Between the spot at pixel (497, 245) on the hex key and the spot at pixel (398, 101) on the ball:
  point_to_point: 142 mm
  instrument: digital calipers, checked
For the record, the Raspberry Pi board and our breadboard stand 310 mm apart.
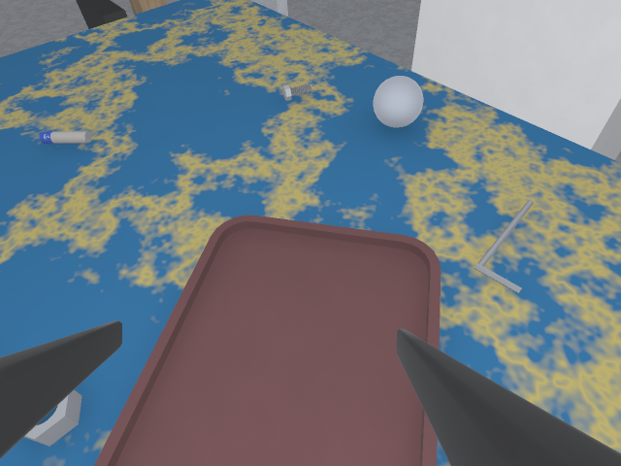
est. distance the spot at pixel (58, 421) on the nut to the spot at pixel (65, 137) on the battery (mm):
265
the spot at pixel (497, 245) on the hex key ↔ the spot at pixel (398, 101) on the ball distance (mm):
142
